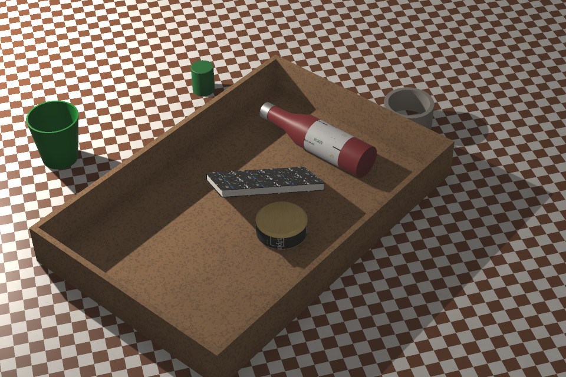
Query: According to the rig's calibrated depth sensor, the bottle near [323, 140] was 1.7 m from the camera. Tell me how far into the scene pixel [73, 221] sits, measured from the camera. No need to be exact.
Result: ~1.6 m
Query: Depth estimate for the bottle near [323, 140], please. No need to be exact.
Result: 1.7 m
